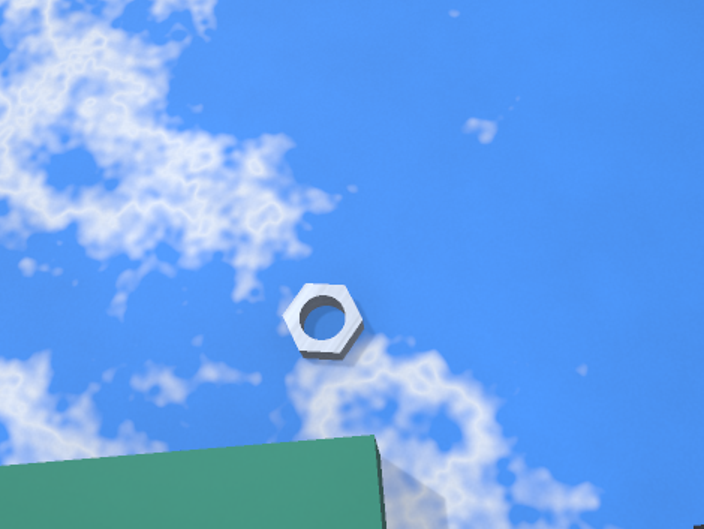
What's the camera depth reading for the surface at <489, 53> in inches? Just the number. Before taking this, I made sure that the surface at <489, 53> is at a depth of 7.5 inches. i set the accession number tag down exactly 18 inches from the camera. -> 7.5
